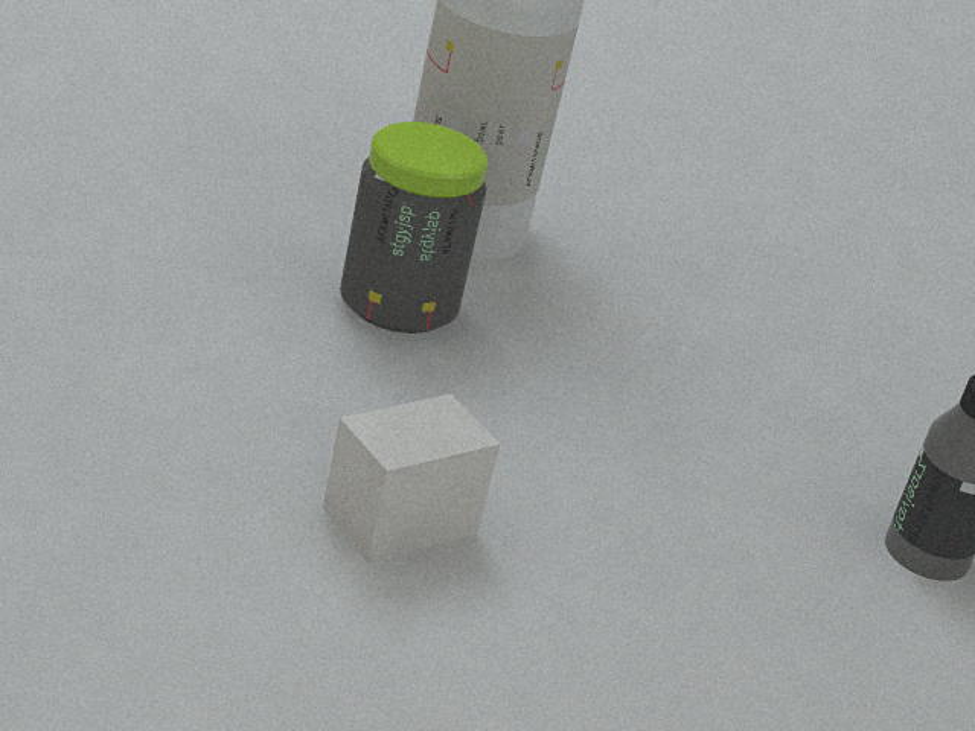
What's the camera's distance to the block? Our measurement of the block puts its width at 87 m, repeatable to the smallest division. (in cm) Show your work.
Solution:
87 m can't be right, so I'll go by the picture.
True size ≈ 8.7 cm
Edge pixels: (325, 496), (496, 458)
Size in pixels = √((496 − 325)² + (496 − 458)²) = 175 px
Focal length ≈ 1760 px
Distance from the camera = focal length × true size / size in pixels = 1760 × 8.7 / 175 = 87.5 cm
